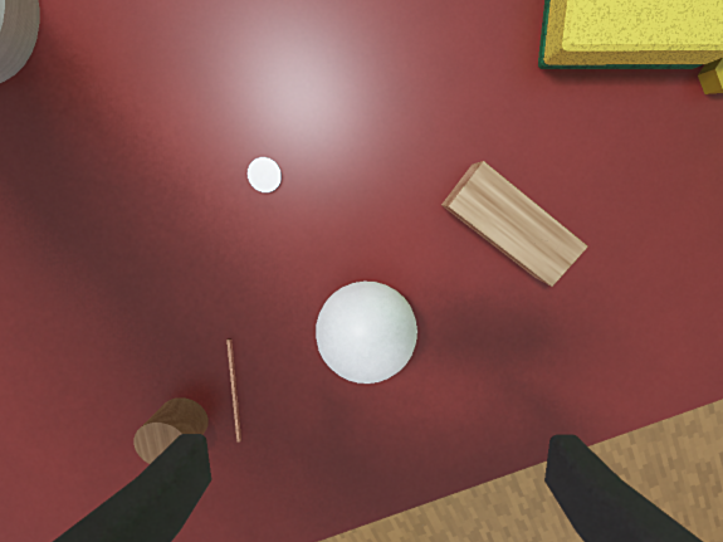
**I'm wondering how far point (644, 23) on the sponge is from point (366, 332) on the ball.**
19cm

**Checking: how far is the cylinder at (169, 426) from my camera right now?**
21.4cm

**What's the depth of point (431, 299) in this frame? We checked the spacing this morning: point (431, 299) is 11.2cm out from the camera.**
11.2cm

